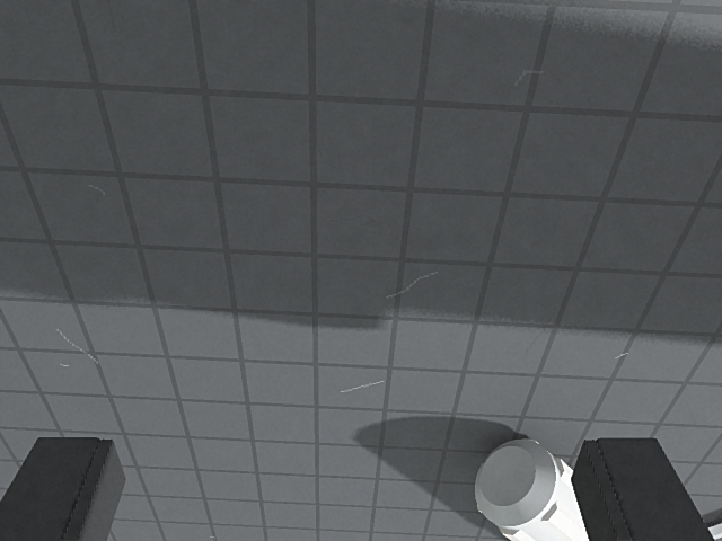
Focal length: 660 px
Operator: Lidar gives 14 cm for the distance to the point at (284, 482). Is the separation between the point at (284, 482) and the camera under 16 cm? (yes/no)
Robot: yes
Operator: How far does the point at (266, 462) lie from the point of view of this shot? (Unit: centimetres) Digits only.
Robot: 13
